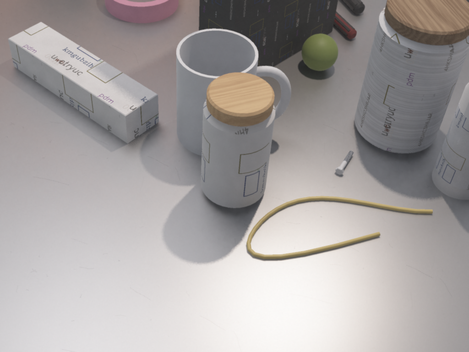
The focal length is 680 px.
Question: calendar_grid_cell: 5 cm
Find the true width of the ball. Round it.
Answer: Maybe 4 cm.

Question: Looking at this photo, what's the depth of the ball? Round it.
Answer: The depth is 78 cm.

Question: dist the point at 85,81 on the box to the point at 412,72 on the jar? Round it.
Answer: ~33 cm

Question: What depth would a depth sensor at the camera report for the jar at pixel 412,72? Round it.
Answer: Depth: 64 cm.

